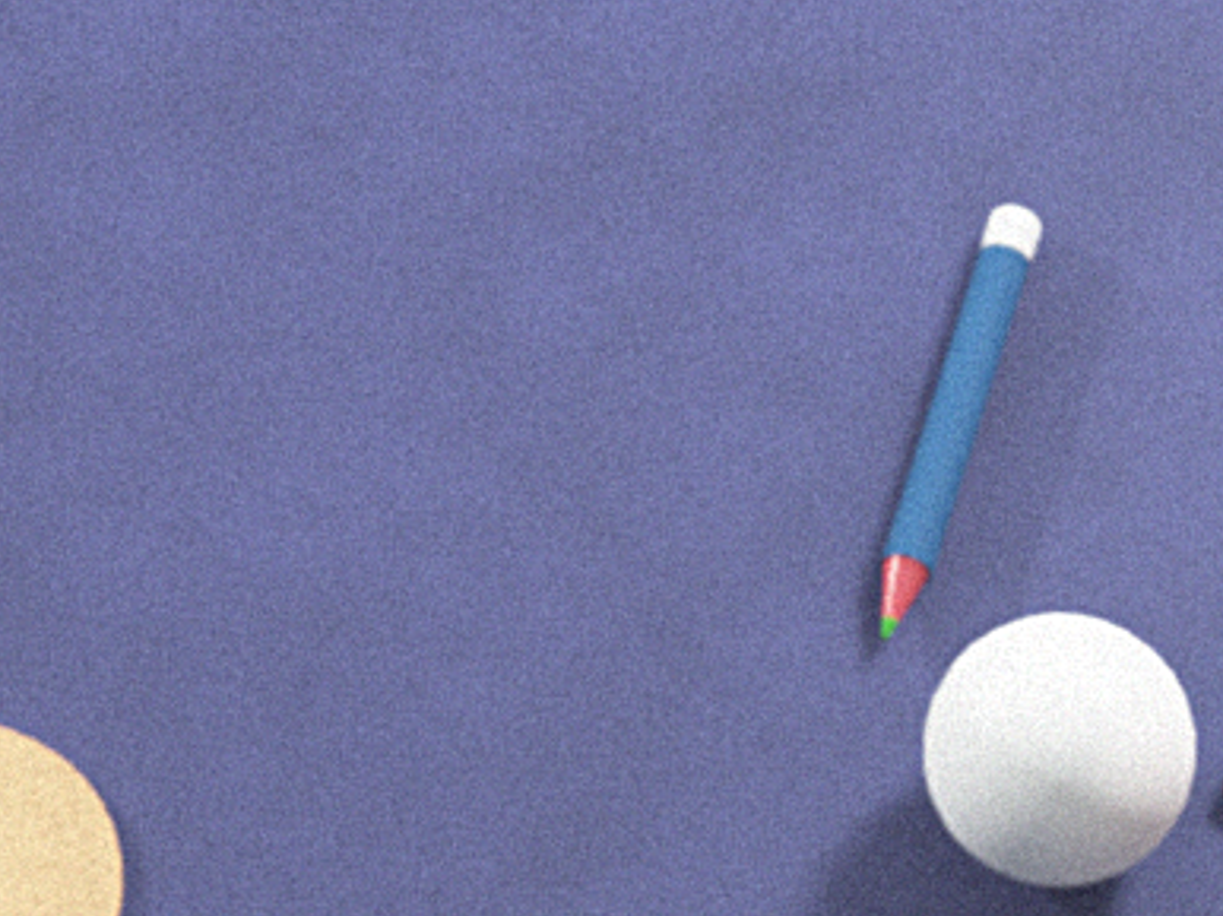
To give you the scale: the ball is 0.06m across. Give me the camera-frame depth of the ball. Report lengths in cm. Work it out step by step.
Real size = 6.0 cm (your figure)
Opposite edges: (926, 751), (1192, 751)
Size in the image = 1192 - 926 = 266 px
Focal length: about 5800 px
Distance from the camera = focal length * real size / size in the image = 5800 * 6.0 / 266 = 130.8 cm
